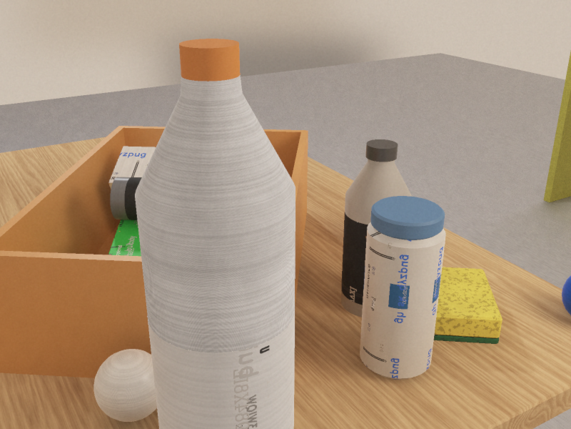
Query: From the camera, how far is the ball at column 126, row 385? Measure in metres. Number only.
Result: 0.48
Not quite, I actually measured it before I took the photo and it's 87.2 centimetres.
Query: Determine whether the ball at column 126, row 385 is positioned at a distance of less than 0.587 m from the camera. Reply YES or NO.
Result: NO
